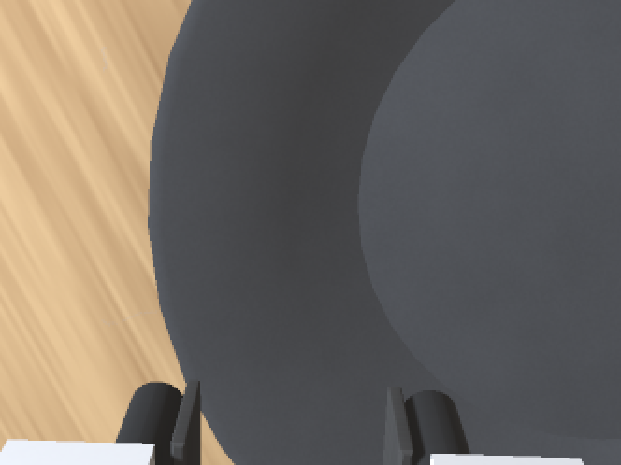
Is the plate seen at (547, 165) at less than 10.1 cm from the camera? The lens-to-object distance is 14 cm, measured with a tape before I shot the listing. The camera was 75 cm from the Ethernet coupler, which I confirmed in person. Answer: No
